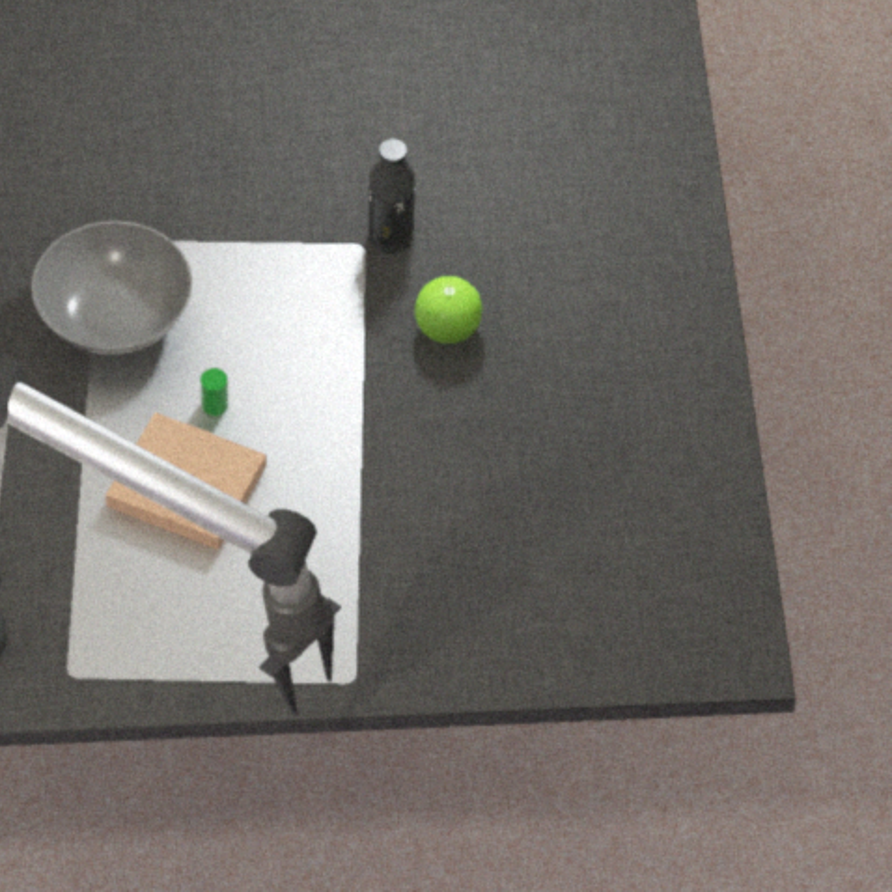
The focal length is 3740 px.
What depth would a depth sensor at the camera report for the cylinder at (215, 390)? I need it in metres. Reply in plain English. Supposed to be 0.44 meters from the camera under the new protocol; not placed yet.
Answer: I'd estimate 4.22 meters.
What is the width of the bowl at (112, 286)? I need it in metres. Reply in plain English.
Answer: Somewhere near 0.18 meters.
